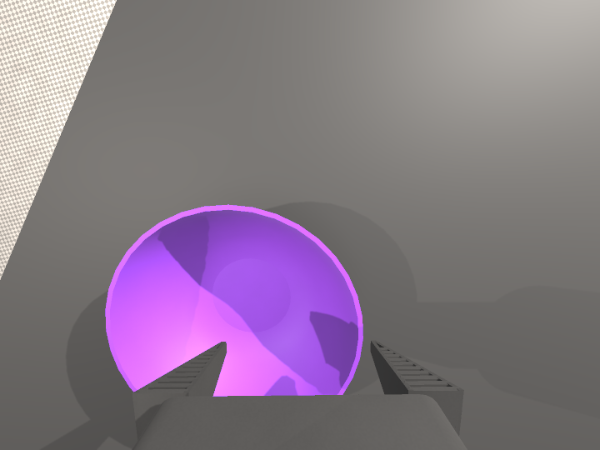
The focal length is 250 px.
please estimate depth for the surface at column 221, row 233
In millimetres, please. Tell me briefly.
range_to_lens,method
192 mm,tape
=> Depth: 192 mm.
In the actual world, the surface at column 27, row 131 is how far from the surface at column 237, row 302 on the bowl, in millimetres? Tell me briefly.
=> Straight line: 1417 mm.
